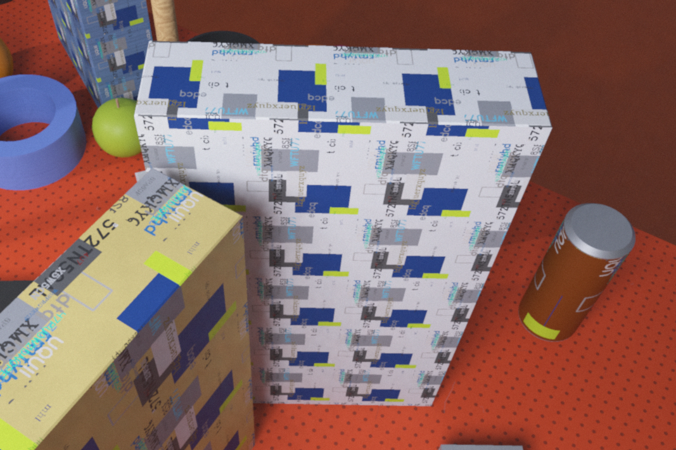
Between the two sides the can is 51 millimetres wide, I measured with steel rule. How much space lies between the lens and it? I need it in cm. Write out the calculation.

Physical size = 5.1 cm (from the question)
Opposite edges: (545, 253), (602, 291)
Apparent size = √((602 − 545)² + (291 − 253)²) = 69 px
Focal length ≈ 720 px
Distance = focal length × physical size ÷ apparent size = 720 × 5.1 ÷ 69 = 53.2 cm
